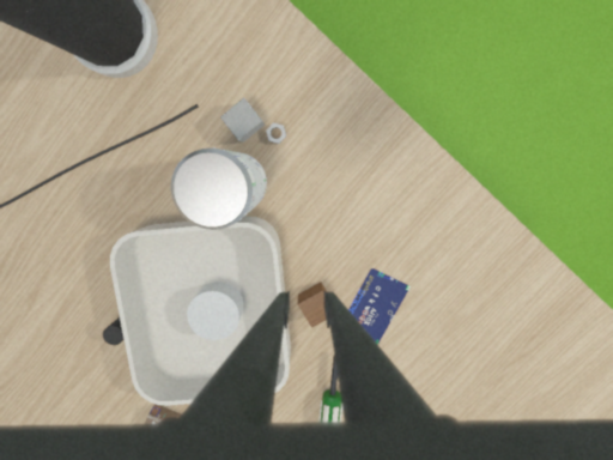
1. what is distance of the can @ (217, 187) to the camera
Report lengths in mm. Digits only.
284
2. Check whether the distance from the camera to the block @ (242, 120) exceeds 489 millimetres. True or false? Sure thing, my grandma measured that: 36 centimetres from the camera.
False.
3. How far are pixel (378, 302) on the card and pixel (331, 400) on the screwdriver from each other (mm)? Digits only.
131
